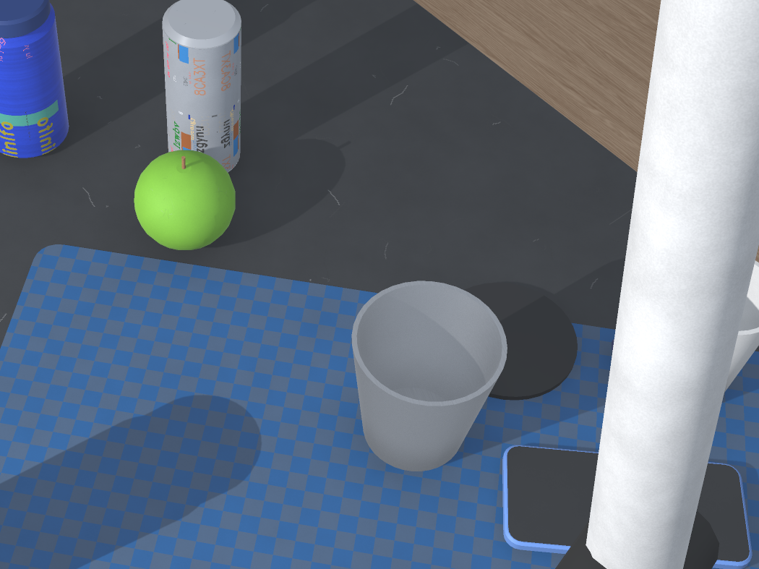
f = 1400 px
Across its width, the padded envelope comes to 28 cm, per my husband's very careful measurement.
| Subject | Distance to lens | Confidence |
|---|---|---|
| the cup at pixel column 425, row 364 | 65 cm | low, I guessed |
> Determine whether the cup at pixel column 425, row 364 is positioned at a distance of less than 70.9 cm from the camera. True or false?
False
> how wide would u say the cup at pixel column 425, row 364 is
8.6 cm
